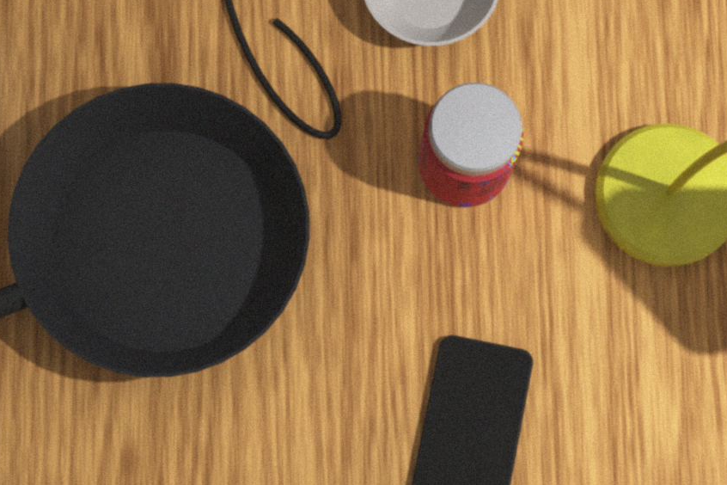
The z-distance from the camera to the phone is 45.9 in.
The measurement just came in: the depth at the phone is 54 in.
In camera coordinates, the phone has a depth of 54 in.
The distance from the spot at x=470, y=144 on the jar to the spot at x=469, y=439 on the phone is 10.8 in.
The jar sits 51.5 in from the camera.
